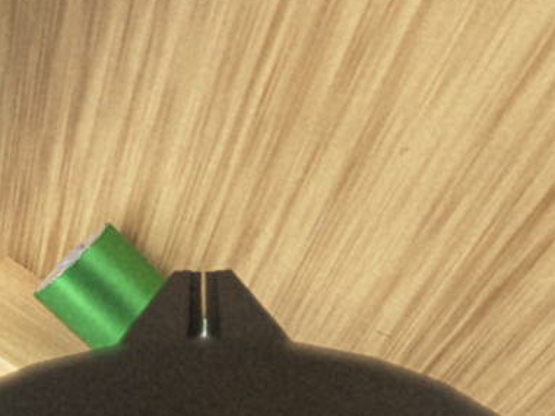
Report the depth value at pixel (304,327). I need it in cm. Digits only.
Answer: 17
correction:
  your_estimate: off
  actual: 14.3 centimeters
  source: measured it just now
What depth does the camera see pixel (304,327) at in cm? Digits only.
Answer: 14.3
